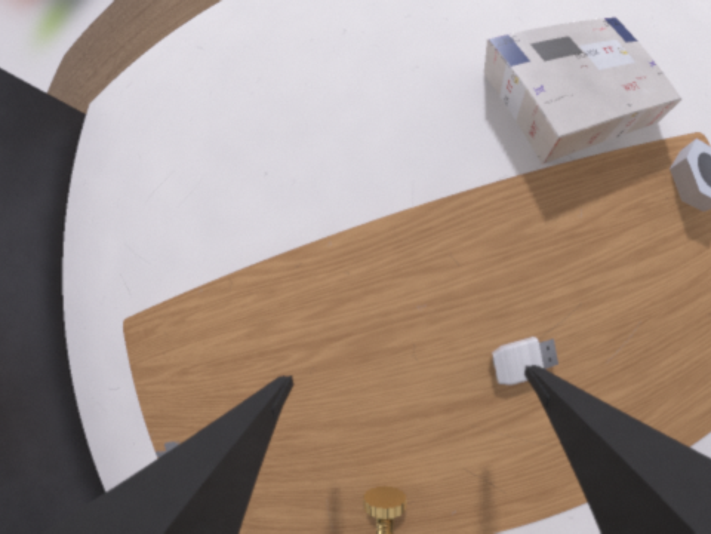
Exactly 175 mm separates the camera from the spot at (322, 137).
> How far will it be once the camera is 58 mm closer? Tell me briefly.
That would be 117 mm.
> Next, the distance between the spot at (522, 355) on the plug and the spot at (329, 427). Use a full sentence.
In the real scene, the spot at (522, 355) on the plug and the spot at (329, 427) are separated by 103 mm, point to point.
